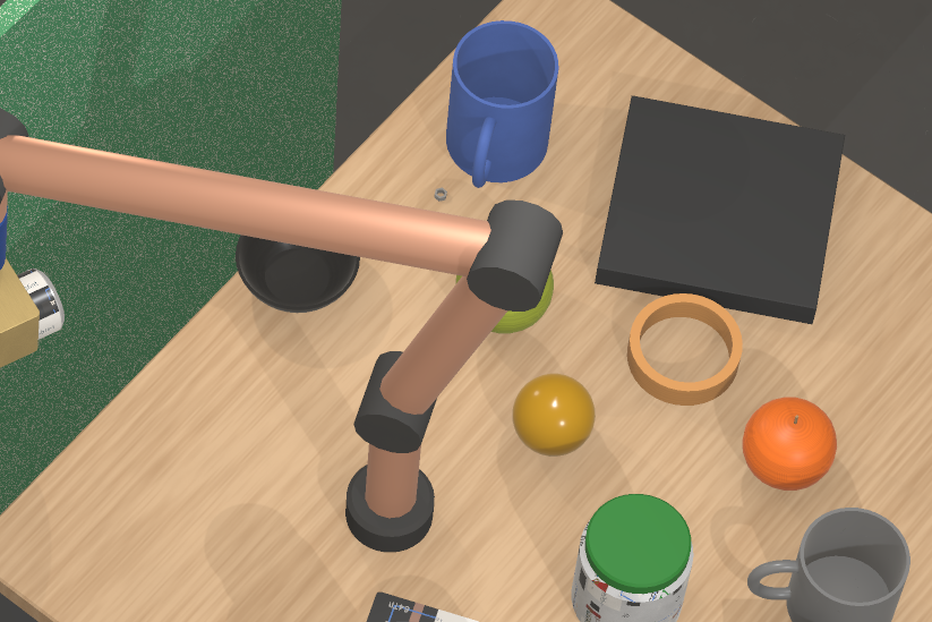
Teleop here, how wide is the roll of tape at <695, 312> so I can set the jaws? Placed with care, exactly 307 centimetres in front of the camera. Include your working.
Distance from the camera ~ 307.0 cm (as stated)
Edge pixels: (630, 336), (738, 363)
Apparent size = sqrt((738 - 630)**2 + (363 - 336)**2) = 111 px
Focal length ~ 3770 px
Actual size = distance from the camera * apparent size / focal length = 307.0 * 111 / 3770 = 9.0 cm
